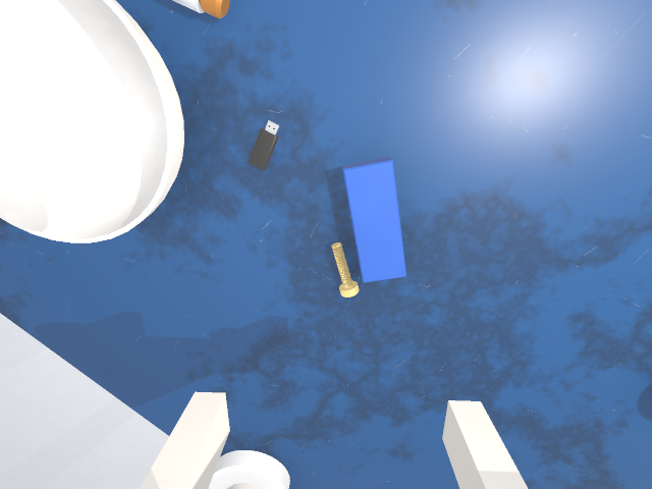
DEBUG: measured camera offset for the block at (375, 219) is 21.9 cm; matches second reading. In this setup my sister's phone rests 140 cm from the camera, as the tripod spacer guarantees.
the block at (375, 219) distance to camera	21.9 cm
